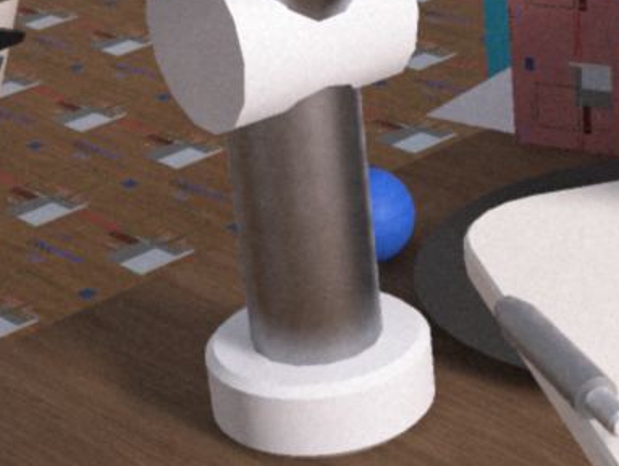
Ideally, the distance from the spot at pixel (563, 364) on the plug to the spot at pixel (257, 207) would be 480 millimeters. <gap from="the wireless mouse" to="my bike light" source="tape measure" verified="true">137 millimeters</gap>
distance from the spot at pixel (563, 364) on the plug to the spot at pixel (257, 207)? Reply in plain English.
Taking depth into account, the spot at pixel (563, 364) on the plug and the spot at pixel (257, 207) are 419 millimeters apart.

